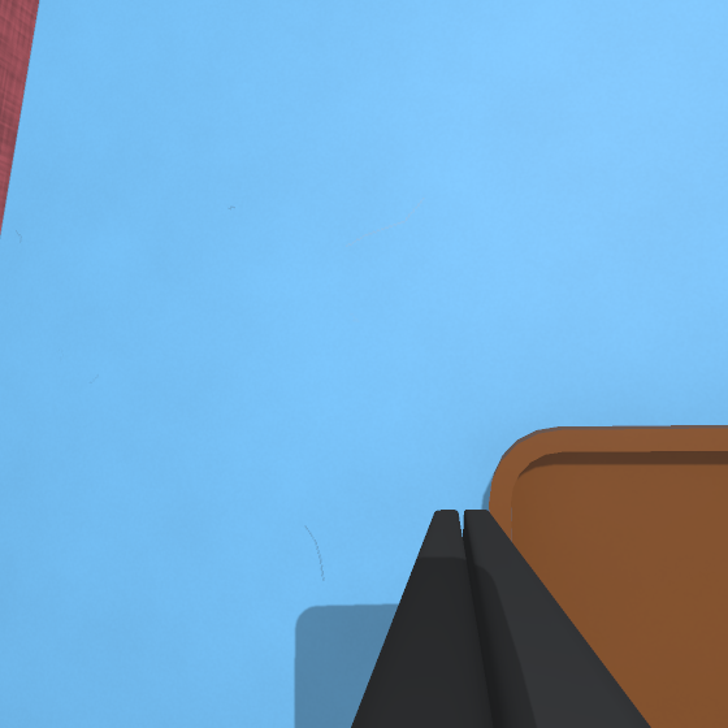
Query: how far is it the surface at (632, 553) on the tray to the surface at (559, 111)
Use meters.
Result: 0.093
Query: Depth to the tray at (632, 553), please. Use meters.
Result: 0.138
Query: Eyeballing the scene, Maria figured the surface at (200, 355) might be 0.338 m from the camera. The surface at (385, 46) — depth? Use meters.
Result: 0.155
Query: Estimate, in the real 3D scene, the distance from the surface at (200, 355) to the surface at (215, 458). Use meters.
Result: 0.024
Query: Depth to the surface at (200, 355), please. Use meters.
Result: 0.162
